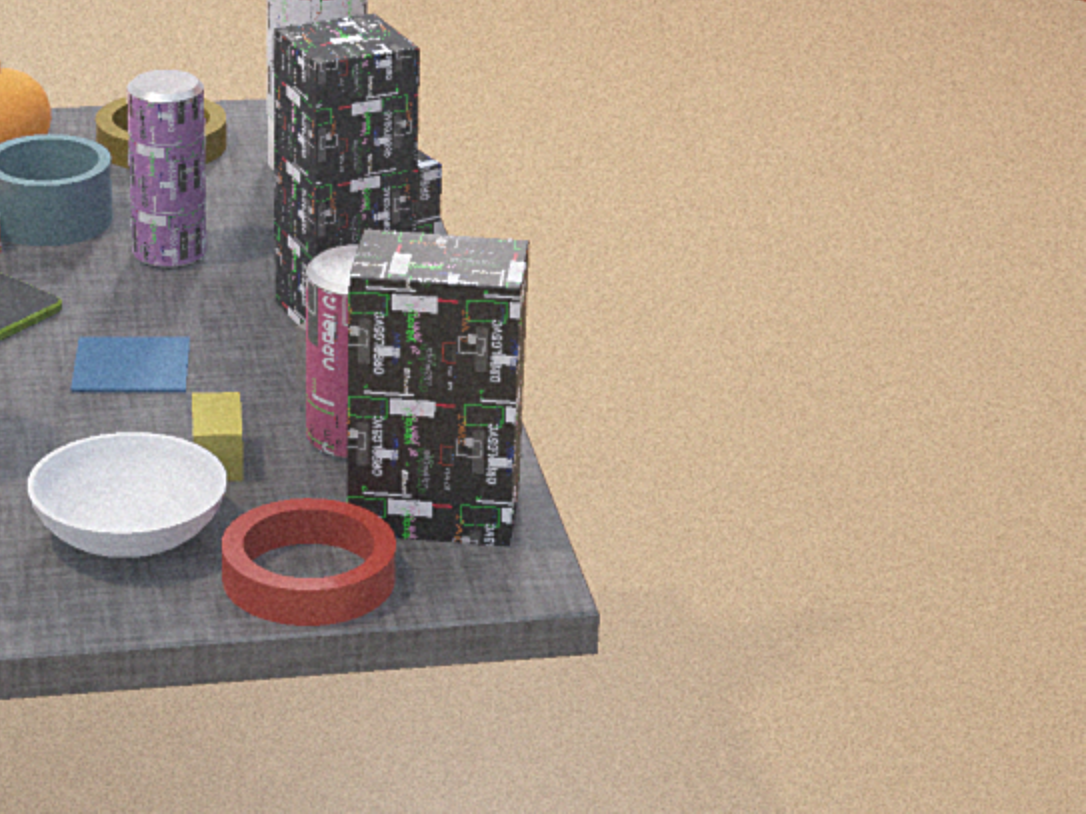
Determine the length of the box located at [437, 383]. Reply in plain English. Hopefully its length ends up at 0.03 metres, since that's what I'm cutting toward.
Around 0.18 metres long.

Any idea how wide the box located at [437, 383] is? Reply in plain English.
0.1 metres, roughly.

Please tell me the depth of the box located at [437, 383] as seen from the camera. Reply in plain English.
It's 1.58 metres away.

